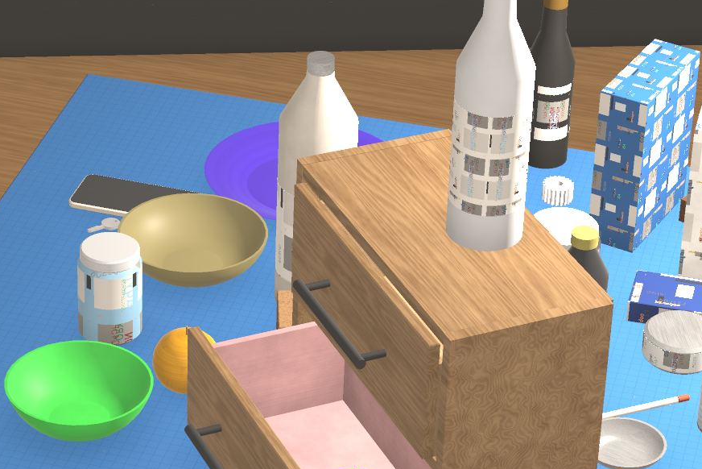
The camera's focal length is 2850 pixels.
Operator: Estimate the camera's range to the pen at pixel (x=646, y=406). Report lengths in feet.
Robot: 10.2 ft
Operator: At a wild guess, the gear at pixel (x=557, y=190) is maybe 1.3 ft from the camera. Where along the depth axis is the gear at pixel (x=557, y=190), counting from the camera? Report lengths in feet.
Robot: 11.3 ft
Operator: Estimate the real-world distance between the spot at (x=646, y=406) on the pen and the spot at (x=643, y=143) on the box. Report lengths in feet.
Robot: 1.2 ft
